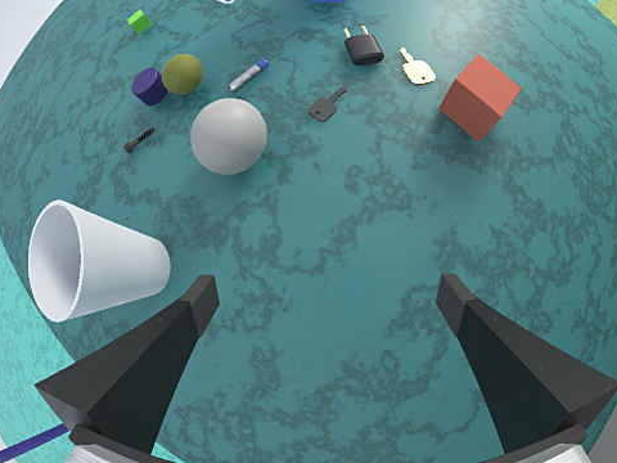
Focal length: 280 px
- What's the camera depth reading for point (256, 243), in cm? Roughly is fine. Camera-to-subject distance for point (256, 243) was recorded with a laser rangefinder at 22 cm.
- 22 cm
